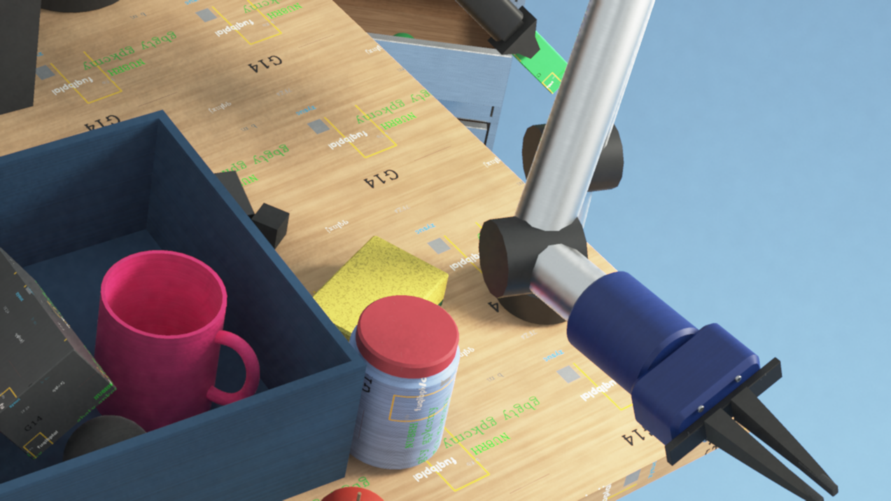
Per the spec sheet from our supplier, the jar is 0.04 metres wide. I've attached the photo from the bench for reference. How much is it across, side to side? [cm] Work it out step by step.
True span ≈ 4.0 cm, as given
There's nothing to calculate: the width is 4.0 cm.
